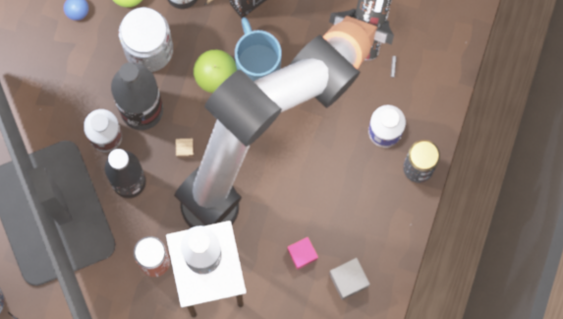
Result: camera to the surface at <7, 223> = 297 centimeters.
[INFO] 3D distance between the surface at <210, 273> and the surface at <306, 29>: 53 centimeters
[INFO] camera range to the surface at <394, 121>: 290 centimeters
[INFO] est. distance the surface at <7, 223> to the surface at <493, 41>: 135 centimeters
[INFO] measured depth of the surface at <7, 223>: 297 centimeters
